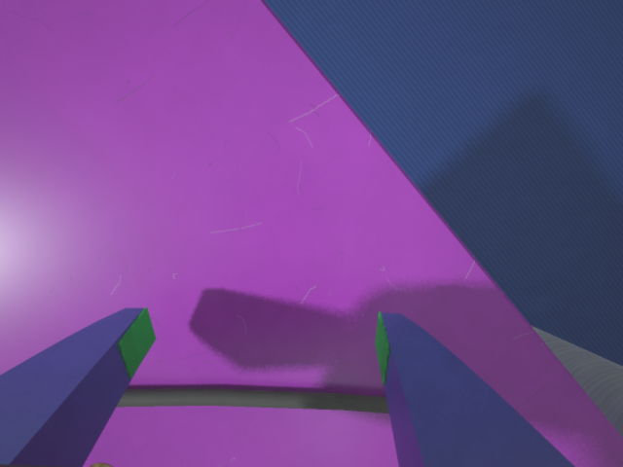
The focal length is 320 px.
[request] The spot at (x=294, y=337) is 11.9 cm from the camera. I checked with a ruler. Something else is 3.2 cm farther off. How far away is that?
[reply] 15.1 cm
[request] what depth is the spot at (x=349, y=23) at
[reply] About 68.9 cm
